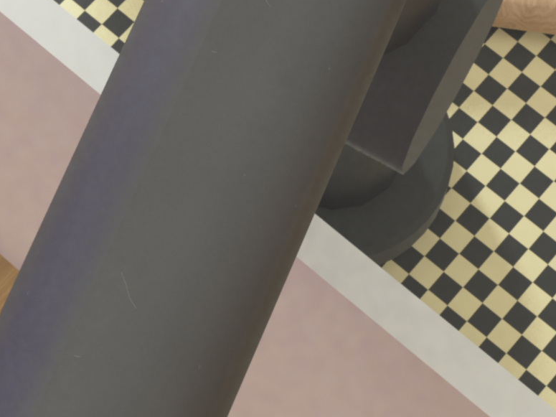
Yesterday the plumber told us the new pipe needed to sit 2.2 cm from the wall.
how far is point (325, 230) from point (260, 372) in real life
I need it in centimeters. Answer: About 31 cm
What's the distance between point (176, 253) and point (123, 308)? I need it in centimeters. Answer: About 2.2 cm
